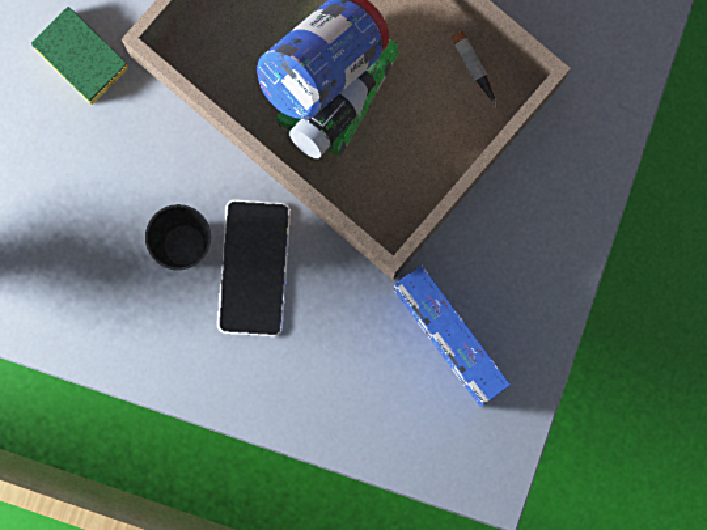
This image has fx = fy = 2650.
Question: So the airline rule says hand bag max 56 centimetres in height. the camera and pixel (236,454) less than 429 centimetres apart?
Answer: Yes.

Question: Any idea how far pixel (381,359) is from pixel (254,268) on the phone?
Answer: It's about 18 centimetres.

